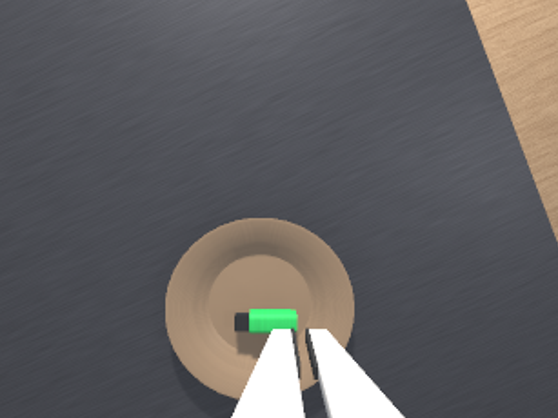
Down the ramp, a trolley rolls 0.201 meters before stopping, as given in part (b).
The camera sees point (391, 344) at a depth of 0.357 meters.
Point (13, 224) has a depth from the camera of 0.316 meters.
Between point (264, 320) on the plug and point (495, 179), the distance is 0.245 meters.
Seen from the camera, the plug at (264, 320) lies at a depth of 0.324 meters.
